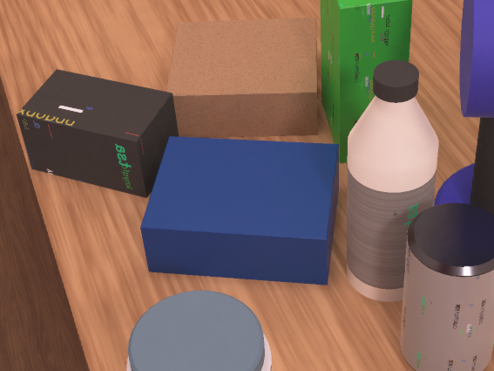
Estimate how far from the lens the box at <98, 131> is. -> around 0.834 m
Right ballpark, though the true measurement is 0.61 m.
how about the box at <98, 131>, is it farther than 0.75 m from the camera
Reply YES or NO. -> NO
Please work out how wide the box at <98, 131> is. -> around 0.097 m
